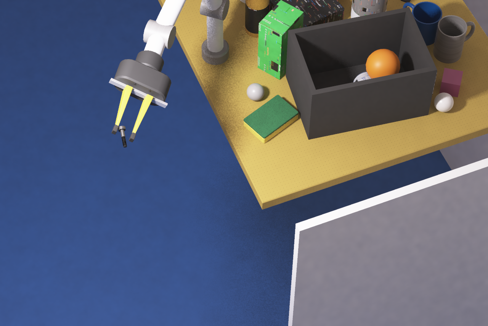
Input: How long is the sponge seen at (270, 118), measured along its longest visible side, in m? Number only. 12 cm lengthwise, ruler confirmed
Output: 0.12
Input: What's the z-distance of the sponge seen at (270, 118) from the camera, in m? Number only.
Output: 3.21
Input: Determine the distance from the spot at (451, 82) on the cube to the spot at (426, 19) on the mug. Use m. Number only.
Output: 0.23
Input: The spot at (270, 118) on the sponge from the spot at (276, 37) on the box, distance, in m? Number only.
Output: 0.19
